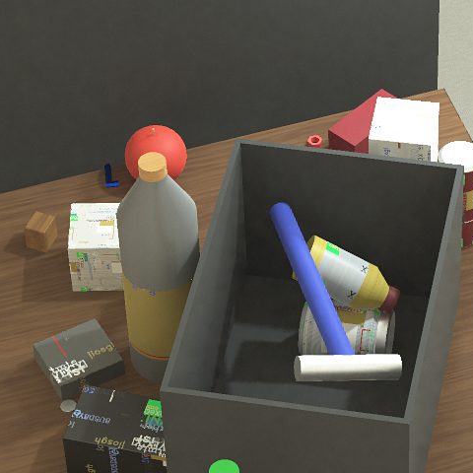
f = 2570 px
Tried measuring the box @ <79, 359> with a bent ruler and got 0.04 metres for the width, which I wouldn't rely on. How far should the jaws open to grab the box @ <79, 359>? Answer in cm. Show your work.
Depth ≈ 292.9 cm
Edges: (44, 374), (112, 344)
Apparent size = sqrt((112 - 44)^2 + (374 - 344)^2) = 74 px
True size = depth * apparent size / focal length = 292.9 * 74 / 2570 = 8.4 cm
